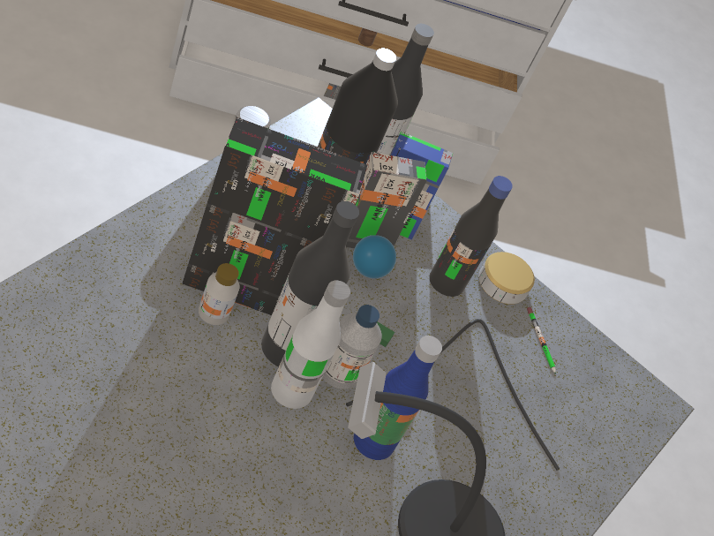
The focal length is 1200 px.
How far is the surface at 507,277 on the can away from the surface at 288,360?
0.45 metres
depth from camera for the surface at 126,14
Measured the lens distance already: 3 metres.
3 metres
